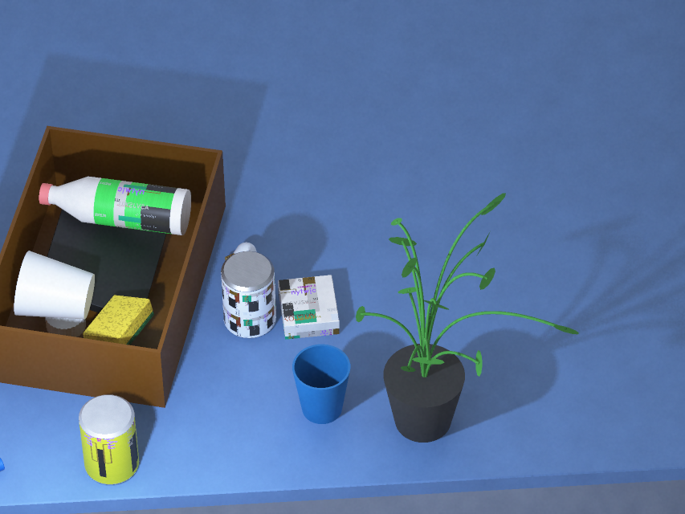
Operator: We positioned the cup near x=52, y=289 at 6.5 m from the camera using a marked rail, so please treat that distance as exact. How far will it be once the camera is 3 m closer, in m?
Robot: 3.5
